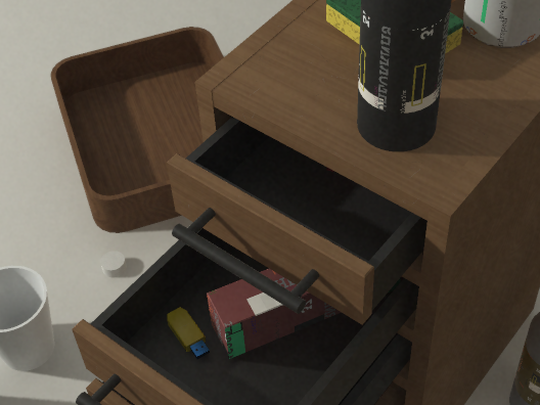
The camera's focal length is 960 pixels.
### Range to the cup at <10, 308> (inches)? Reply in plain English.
The camera depth at the cup at <10, 308> is 43.6 inches.

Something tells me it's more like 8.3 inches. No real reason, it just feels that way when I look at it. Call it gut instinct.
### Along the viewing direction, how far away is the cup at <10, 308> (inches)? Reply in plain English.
In camera coordinates, the cup at <10, 308> has a depth of 43.6 inches.

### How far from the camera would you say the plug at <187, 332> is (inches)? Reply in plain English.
The range from the camera to the plug at <187, 332> is 31.3 inches.

